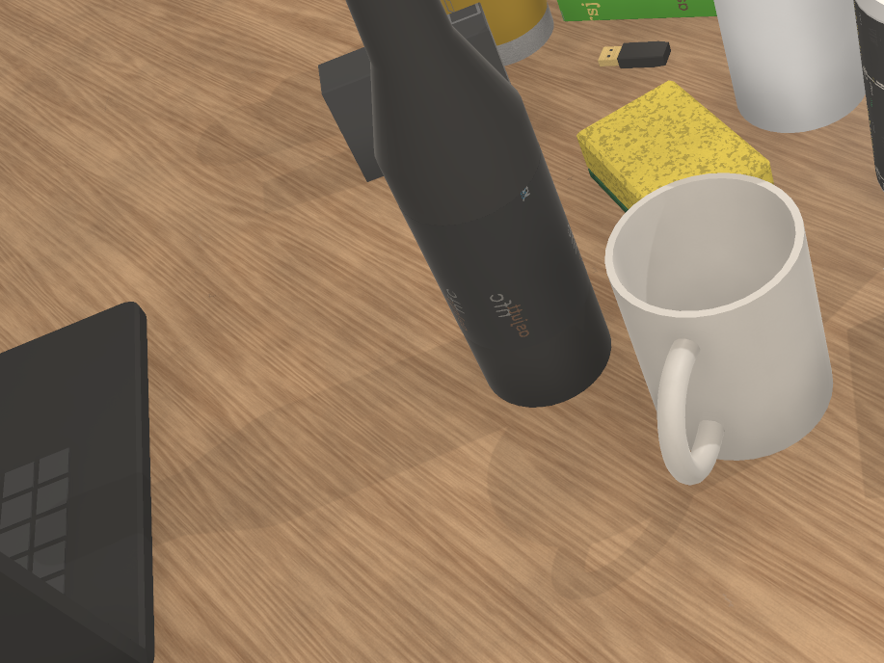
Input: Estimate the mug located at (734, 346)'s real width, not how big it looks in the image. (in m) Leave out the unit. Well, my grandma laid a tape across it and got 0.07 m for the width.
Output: 0.07
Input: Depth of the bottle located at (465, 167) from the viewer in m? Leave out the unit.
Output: 0.447
